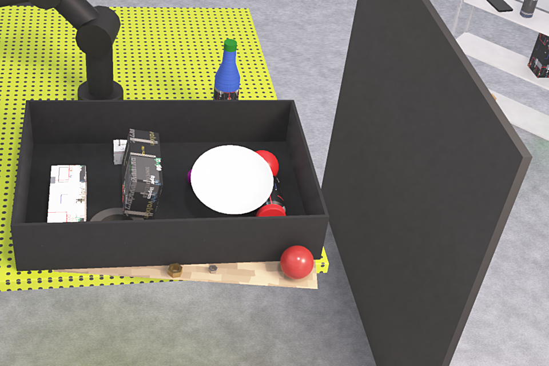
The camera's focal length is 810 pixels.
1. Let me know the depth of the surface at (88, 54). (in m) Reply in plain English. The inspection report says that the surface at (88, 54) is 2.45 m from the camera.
It's 2.45 m away.
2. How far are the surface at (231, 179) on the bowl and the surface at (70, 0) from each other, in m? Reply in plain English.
I get 0.72 m.
